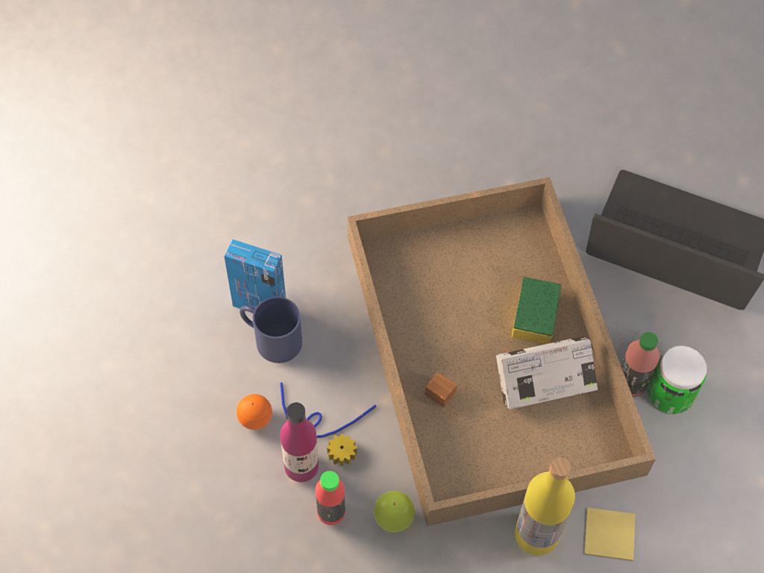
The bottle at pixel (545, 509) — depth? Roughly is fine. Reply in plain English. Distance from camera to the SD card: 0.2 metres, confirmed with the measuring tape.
About 2 metres.
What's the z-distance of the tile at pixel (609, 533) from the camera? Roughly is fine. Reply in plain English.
It's about 2.2 metres away.
